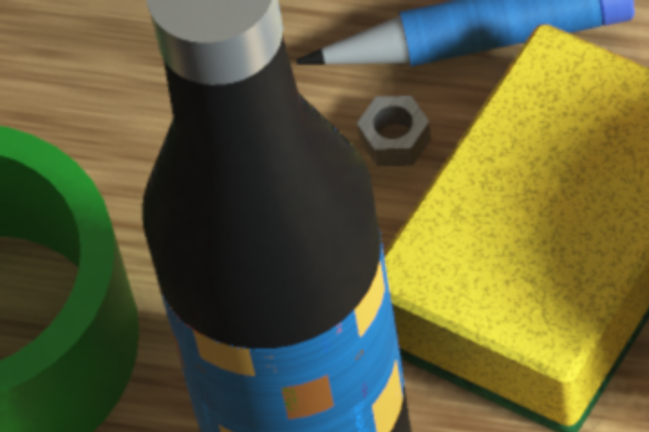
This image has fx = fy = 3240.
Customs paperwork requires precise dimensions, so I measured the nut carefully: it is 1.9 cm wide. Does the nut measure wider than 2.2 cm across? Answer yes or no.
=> no
